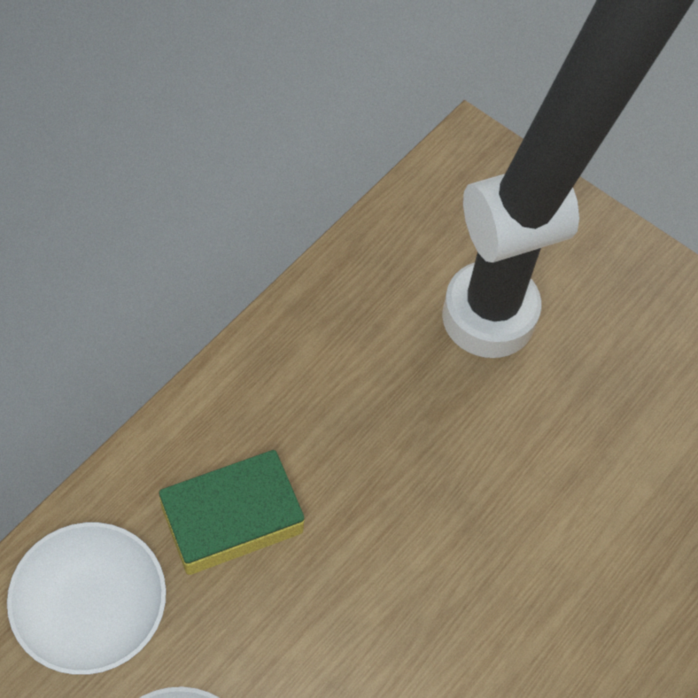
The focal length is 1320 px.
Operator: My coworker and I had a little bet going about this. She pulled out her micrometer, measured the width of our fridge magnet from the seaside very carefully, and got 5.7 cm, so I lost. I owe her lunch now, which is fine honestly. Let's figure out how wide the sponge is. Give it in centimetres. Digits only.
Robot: 6.7
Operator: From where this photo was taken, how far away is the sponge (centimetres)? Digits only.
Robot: 99.2
